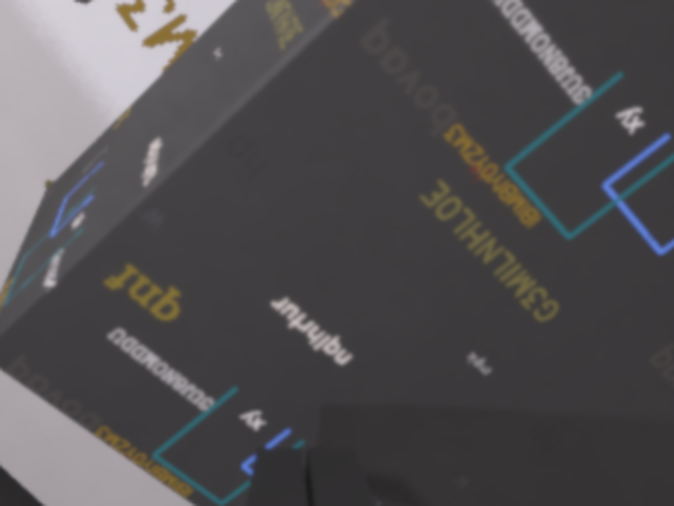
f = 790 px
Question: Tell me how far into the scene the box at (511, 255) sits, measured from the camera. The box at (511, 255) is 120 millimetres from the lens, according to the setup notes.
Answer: 120 millimetres.

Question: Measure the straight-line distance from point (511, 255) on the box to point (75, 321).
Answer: Around 65 millimetres.

